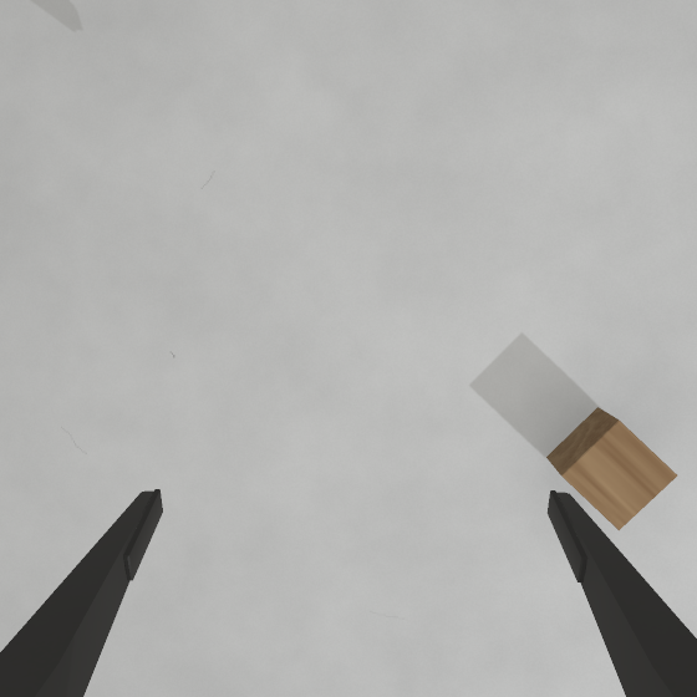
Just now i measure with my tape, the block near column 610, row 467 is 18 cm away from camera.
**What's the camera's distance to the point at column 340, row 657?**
~21.5 cm

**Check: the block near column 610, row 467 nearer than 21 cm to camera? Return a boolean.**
true

